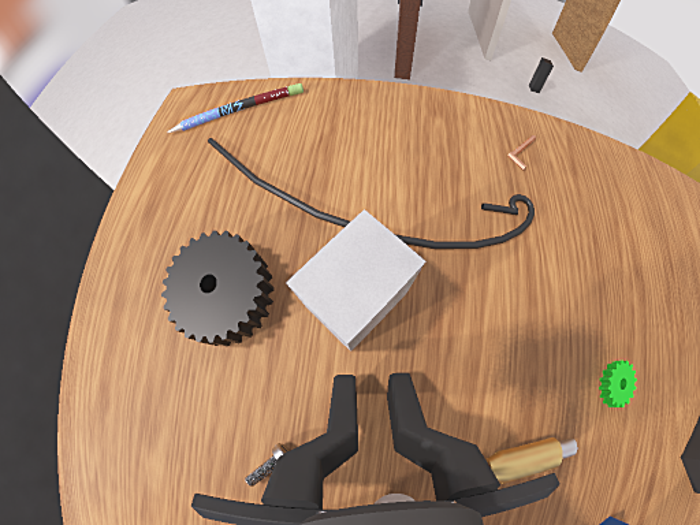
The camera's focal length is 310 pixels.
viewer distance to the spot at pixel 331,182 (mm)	172
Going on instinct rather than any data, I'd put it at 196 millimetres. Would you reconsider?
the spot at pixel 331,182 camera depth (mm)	172
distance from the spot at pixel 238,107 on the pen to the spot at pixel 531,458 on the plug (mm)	275
